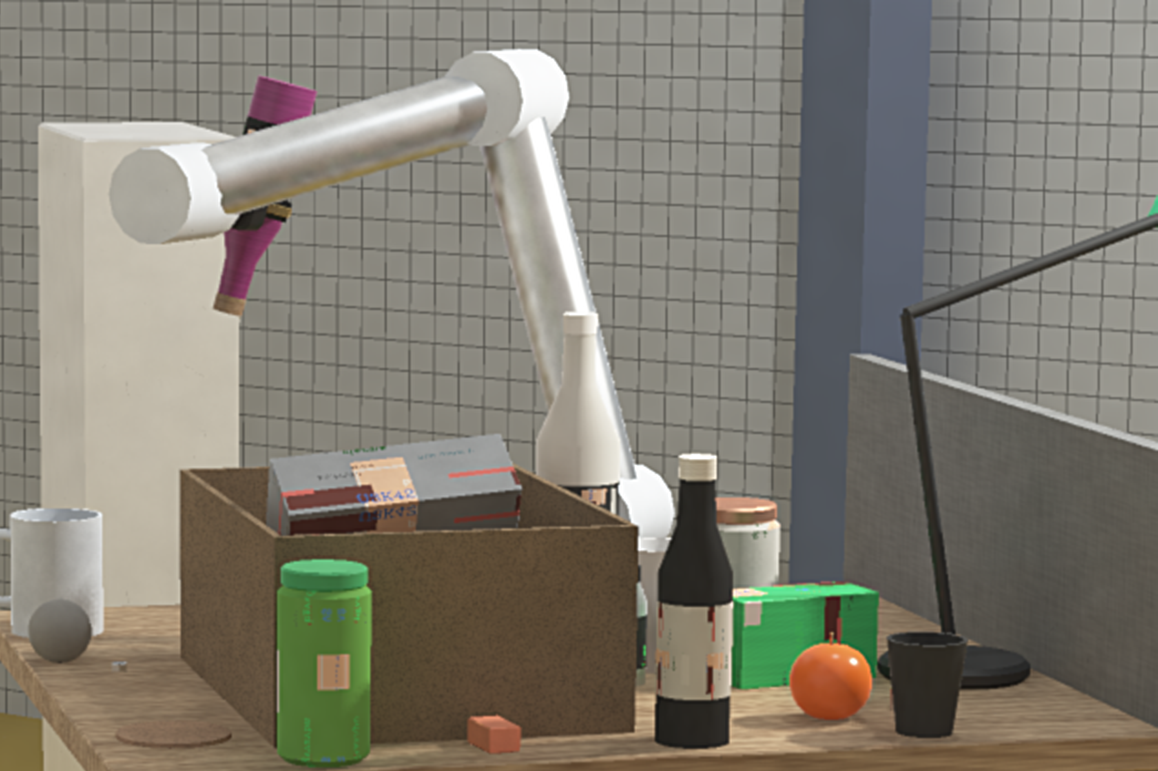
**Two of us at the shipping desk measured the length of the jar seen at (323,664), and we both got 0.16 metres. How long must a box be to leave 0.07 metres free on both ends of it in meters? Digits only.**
0.3

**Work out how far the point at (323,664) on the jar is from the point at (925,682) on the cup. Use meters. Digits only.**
0.5

